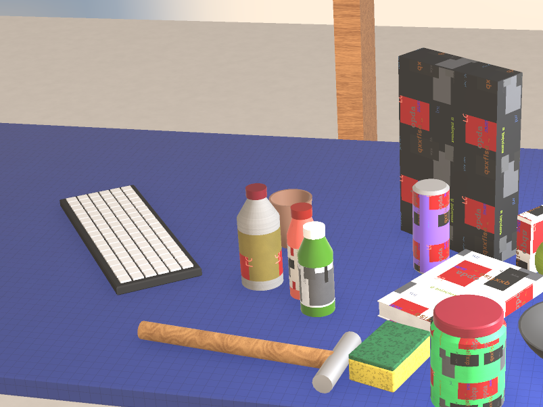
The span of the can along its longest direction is 0.13 meters.
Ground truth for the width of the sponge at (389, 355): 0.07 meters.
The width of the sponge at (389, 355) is 0.07 meters.
